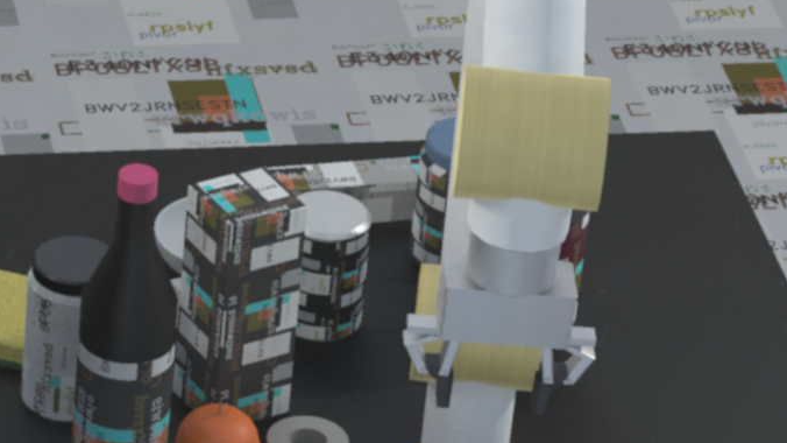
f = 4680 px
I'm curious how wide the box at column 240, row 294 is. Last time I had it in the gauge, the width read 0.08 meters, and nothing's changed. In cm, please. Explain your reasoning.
Real size = 8.0 cm (given)
No estimate is needed, so the answer is 8.0 cm.
